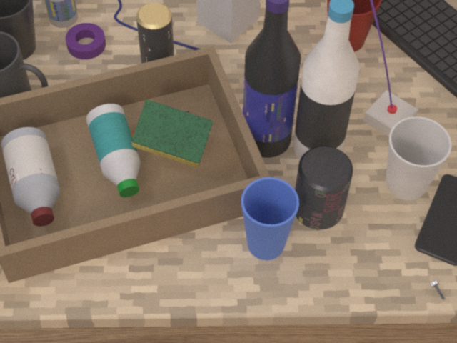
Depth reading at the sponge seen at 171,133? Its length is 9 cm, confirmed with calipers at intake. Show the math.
Physical size ≈ 9.0 cm (from the question)
Opposite edges: (138, 122), (205, 144)
Size in the image = √((205 − 138)² + (144 − 122)²) = 71 px
Focal length ≈ 860 px
Distance = focal length × physical size / size in the image = 860 × 9.0 / 71 = 109.0 cm
